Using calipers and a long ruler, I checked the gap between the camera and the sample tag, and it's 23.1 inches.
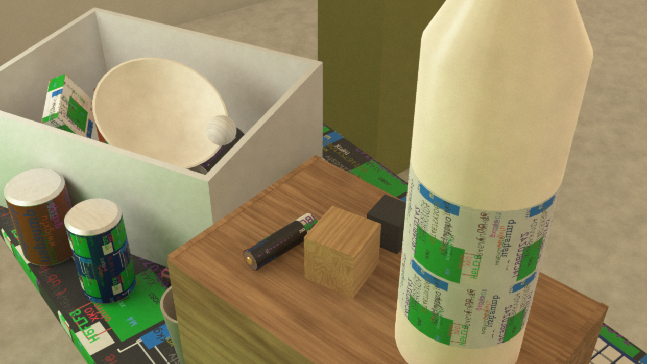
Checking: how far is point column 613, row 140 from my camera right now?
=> 110.9 inches.
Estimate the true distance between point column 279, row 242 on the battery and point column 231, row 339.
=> 3.3 inches.
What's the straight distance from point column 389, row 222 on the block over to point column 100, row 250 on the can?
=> 16.9 inches.
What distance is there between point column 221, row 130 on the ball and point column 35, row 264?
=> 11.8 inches.
